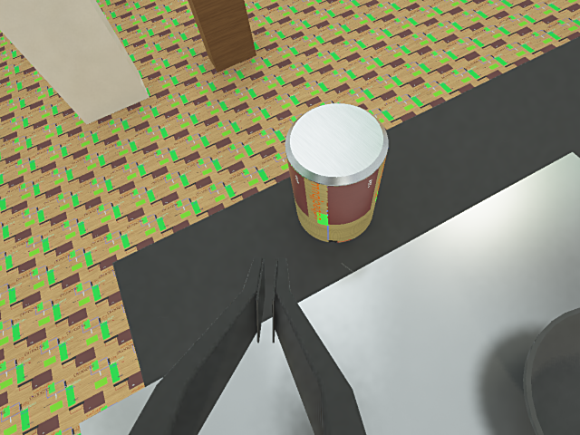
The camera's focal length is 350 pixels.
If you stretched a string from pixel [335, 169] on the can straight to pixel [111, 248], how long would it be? About 54.1 inches.
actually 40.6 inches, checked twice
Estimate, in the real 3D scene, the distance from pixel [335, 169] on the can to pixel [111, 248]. 40.6 inches.
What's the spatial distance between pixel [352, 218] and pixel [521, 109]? About 7.4 inches.
